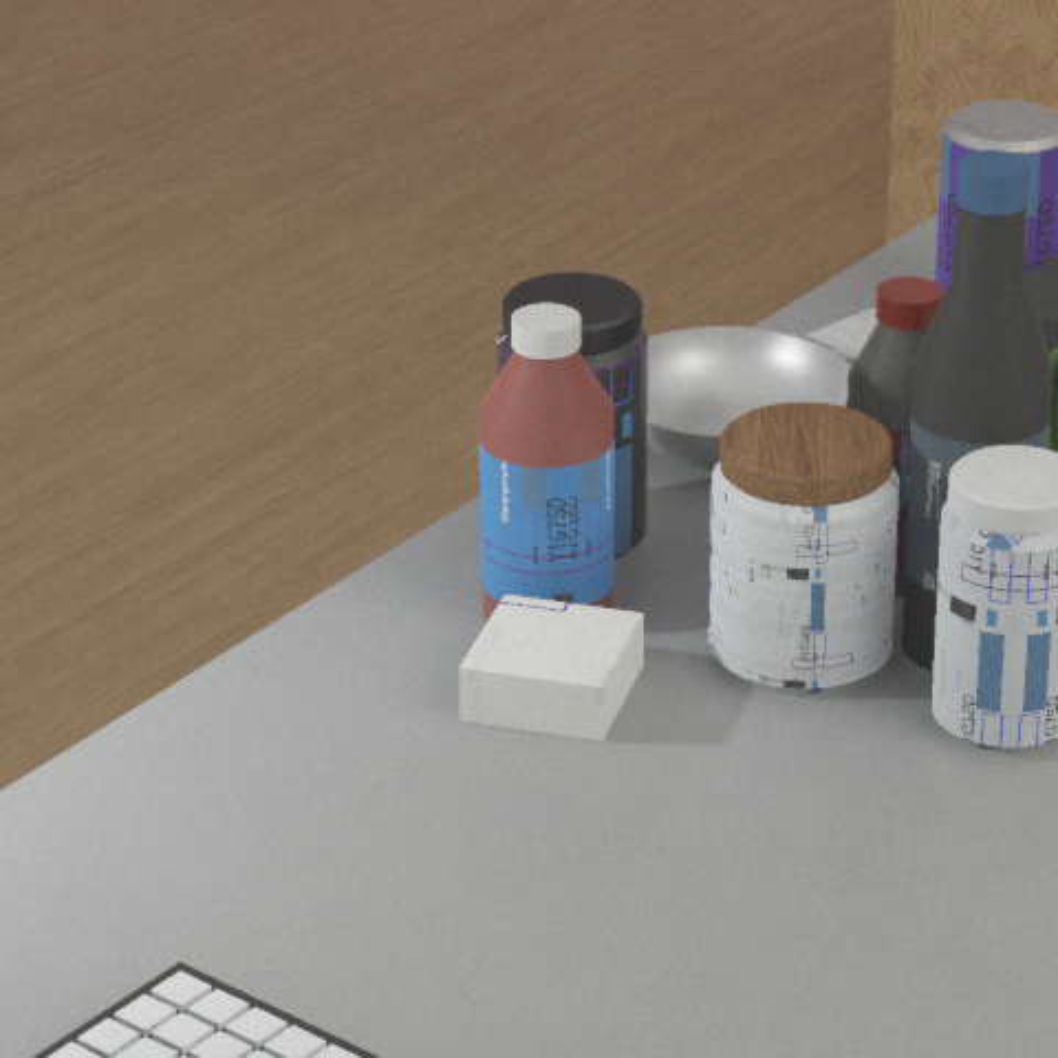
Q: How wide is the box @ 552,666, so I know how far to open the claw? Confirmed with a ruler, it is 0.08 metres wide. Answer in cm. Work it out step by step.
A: Actual span ≈ 8.0 cm, as given
Answer: 8.0 cm
